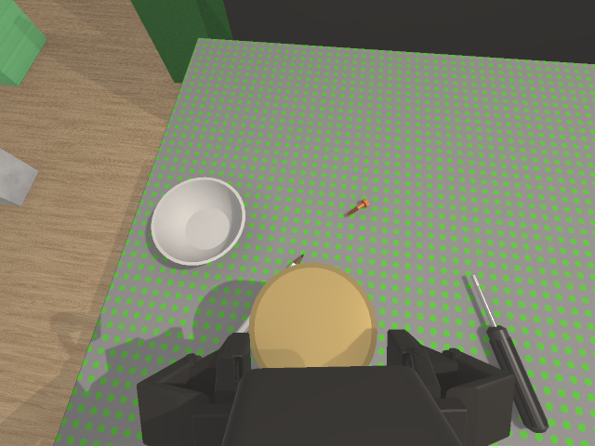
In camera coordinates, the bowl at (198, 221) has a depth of 0.303 m.
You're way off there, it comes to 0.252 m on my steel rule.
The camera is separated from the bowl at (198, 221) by 0.252 m.
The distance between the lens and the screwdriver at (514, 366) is 0.197 m.
